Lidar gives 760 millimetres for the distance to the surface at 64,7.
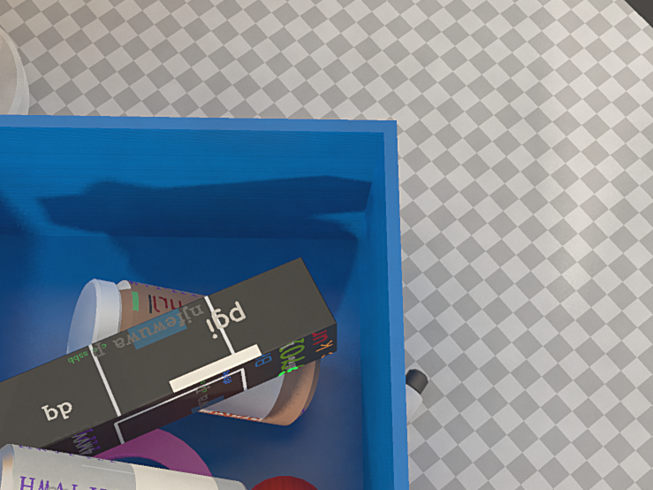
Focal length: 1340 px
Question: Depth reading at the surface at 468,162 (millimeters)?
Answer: 741 millimetres.

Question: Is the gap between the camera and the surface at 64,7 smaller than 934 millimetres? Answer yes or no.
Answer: Yes.

